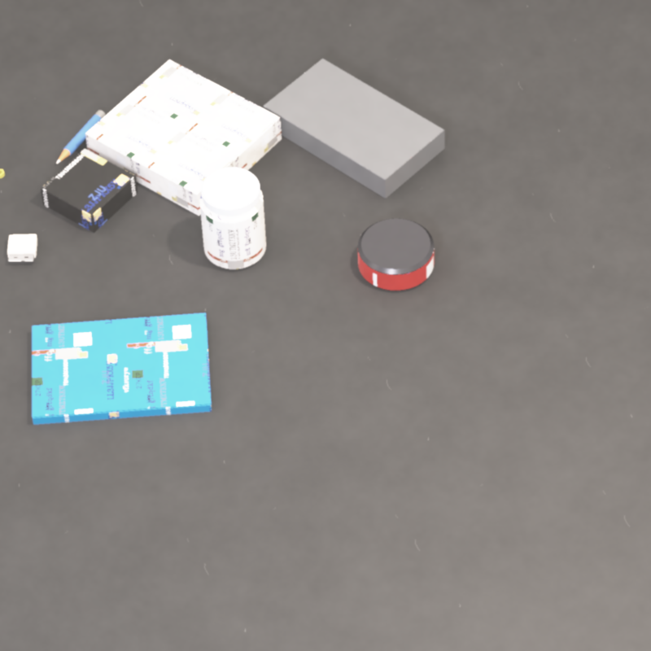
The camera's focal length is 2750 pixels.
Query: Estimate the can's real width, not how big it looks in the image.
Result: 0.08m
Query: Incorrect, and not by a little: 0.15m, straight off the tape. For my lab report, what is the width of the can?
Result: 0.15m
